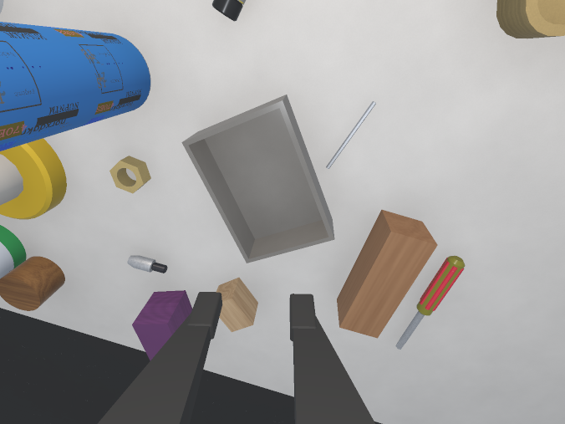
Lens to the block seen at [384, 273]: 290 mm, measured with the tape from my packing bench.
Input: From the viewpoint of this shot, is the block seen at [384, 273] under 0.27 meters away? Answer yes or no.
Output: No
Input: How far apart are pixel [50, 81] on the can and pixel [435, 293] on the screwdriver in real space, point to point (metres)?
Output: It comes to 0.374 meters.
